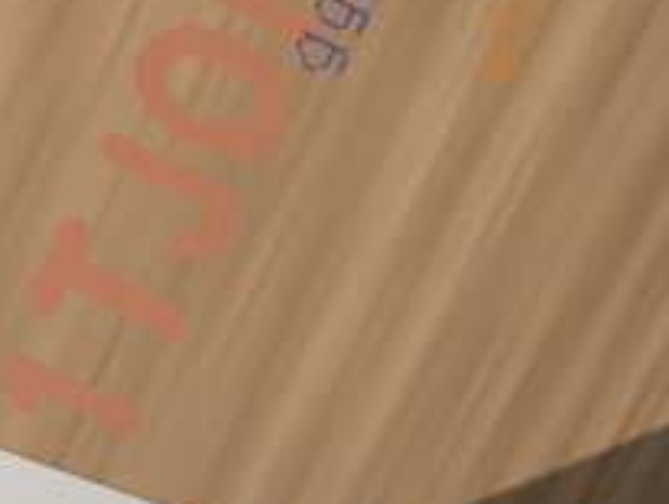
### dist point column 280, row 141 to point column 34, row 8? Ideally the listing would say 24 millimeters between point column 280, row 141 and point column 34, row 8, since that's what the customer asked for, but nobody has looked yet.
The straight-line distance between point column 280, row 141 and point column 34, row 8 is 28 millimeters.

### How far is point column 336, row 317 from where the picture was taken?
The scene depth at point column 336, row 317 is 139 millimeters.

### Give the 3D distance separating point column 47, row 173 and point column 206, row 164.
In the real scene, point column 47, row 173 and point column 206, row 164 are separated by 16 millimeters, point to point.

